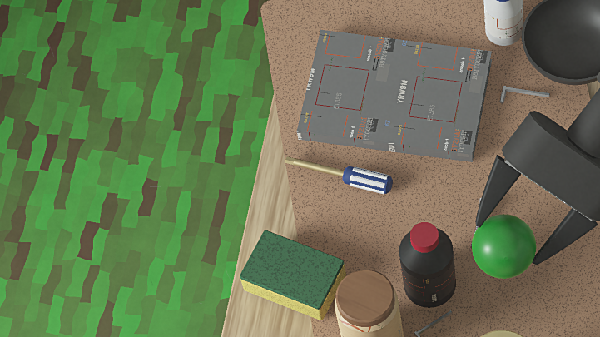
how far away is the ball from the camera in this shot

2.04 metres

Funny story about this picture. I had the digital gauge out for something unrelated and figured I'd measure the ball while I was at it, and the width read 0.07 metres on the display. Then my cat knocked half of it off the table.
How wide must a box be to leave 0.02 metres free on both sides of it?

0.11 metres

